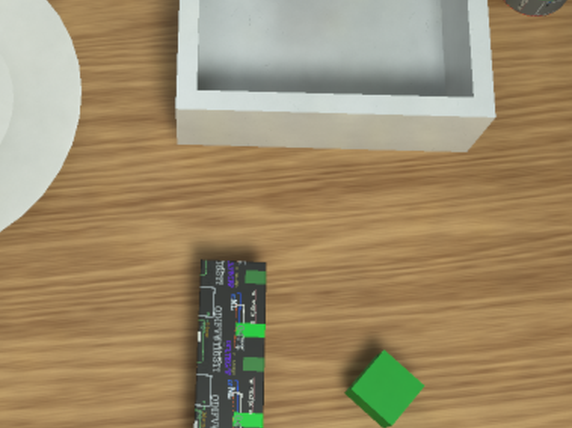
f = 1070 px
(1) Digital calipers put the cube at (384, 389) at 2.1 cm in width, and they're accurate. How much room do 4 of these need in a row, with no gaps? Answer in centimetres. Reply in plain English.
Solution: That comes to 8.4 cm.
